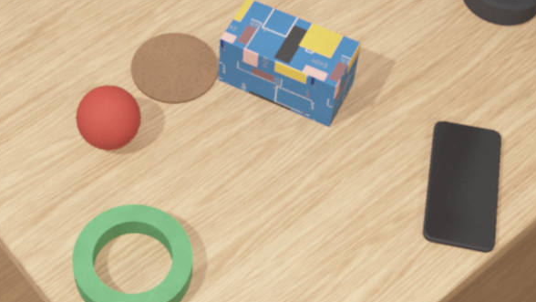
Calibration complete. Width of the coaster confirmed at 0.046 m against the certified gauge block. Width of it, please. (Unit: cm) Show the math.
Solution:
Real span ≈ 4.6 cm (your figure)
Answer: 4.6 cm
